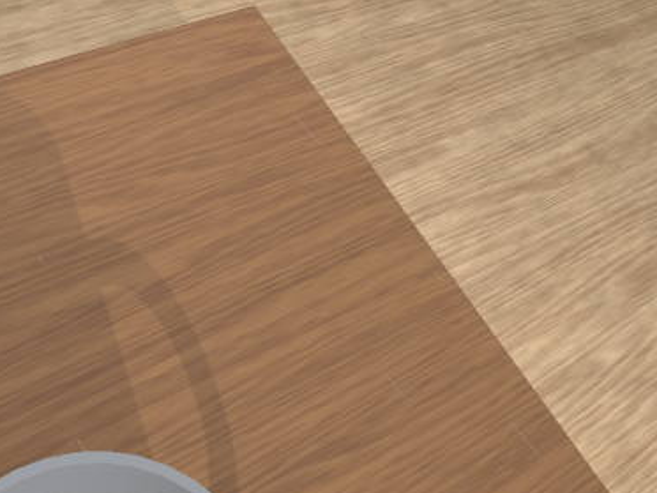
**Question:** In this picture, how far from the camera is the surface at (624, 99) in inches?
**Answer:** 62.1 inches.

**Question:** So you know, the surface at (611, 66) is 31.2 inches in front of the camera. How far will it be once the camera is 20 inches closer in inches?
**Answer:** 11.2 inches.

